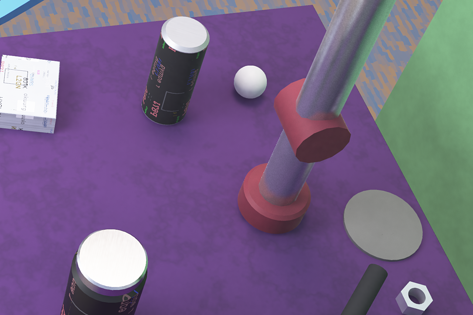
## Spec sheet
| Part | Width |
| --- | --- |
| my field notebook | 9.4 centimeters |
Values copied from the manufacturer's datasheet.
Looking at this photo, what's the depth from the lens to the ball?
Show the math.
Physical span ≈ 3.9 cm
Edges: (234, 82), (266, 82)
Span in pixels = 266 - 234 = 32 px
Focal length ≈ 1020 px
Depth = focal length * physical span / span in pixels = 1020 * 3.9 / 32 = 124.3 cm
